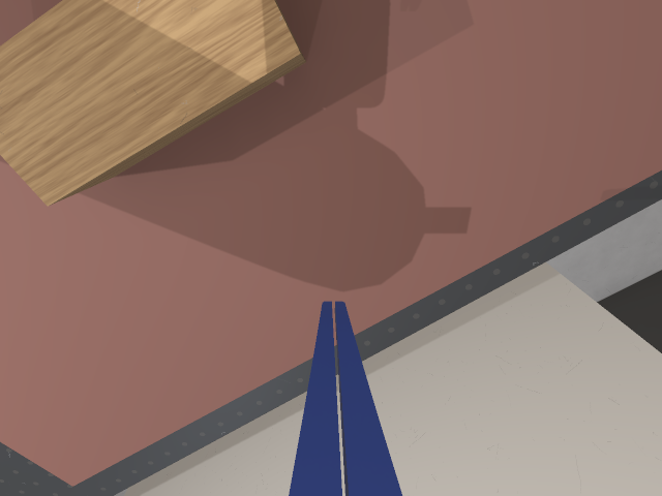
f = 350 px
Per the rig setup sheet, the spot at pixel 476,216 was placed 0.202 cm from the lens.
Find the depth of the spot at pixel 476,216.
It looks closer to 0.202m, so I'd double-check that 0.202 cm.
